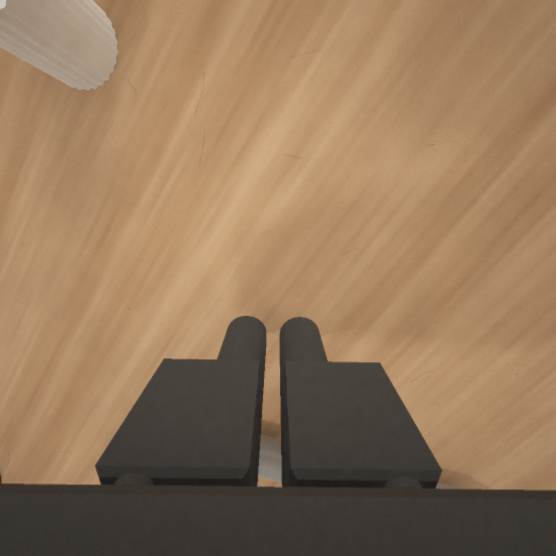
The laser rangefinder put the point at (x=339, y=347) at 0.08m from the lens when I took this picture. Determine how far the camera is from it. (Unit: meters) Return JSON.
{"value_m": 0.08}
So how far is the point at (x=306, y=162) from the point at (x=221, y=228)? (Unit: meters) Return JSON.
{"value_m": 0.03}
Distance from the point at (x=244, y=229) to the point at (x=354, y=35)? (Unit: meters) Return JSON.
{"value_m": 0.05}
